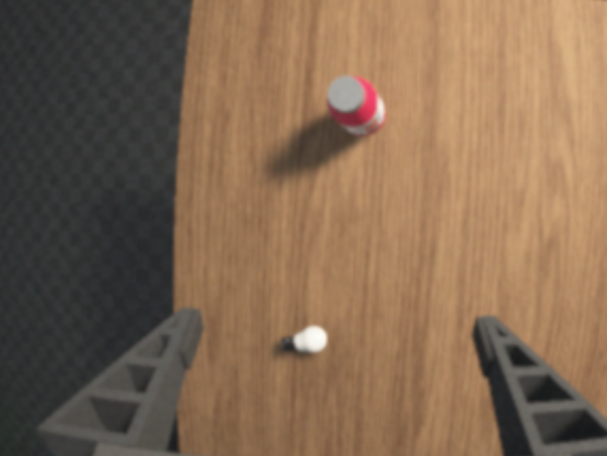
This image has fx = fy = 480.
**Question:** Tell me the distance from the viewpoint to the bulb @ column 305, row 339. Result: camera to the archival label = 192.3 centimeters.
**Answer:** 49.6 centimeters.

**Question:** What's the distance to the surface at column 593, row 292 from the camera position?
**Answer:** 43.8 centimeters.

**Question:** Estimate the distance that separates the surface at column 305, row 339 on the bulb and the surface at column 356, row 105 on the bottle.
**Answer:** 24.6 centimeters.

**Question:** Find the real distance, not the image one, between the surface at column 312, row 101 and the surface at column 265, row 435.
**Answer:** 39 centimeters.

